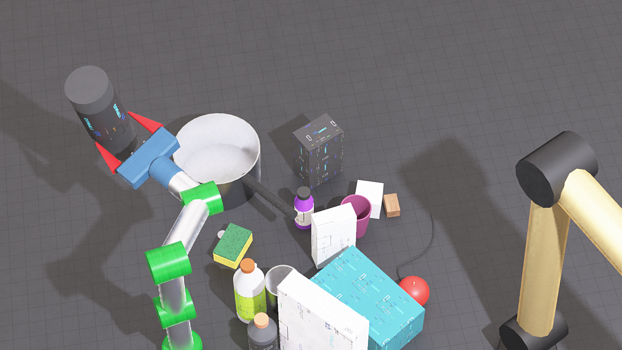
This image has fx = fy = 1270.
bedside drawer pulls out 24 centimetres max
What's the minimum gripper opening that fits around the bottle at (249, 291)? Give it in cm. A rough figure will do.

6 centimetres

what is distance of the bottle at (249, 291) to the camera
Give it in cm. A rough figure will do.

266 centimetres

